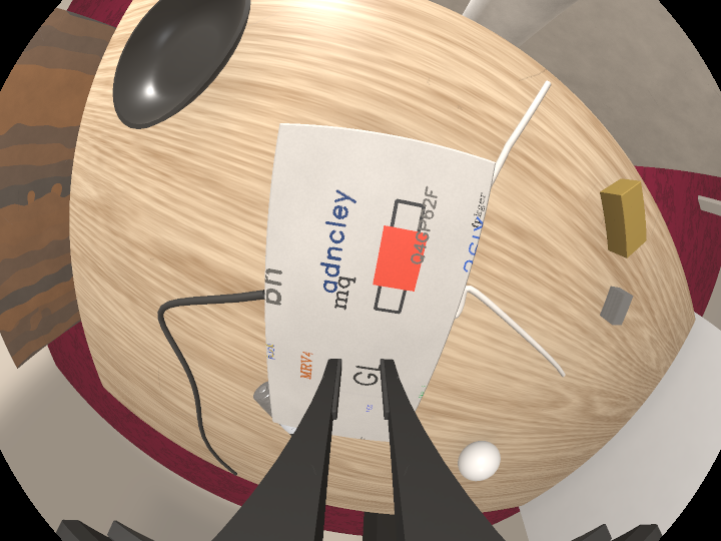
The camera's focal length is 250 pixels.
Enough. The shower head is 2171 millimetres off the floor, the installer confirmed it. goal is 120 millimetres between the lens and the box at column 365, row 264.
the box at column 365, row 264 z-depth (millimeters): 87
